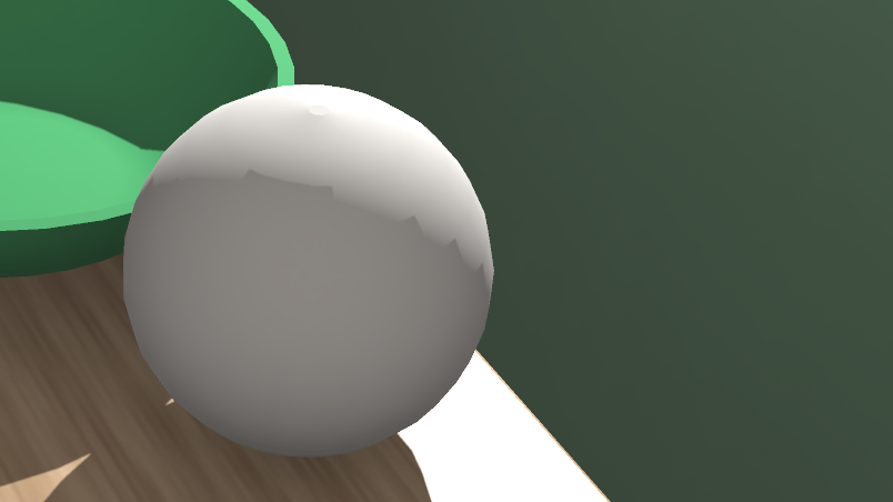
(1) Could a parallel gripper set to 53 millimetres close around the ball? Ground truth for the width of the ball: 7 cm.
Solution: no
